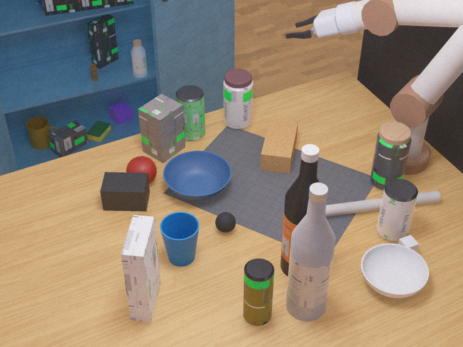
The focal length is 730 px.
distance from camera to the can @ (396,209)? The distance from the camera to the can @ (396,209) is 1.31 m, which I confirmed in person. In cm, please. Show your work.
Distance from the camera ≈ 131.0 cm, as given
Answer: 131.0 cm
